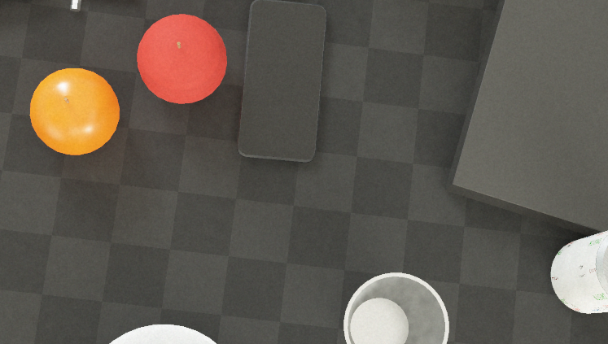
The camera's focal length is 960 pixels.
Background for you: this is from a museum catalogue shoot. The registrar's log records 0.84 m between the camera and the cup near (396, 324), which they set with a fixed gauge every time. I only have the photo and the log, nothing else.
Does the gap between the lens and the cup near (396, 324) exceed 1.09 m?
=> no
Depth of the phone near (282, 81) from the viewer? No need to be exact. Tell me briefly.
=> Measured from the camera, the phone near (282, 81) is 0.87 m away.
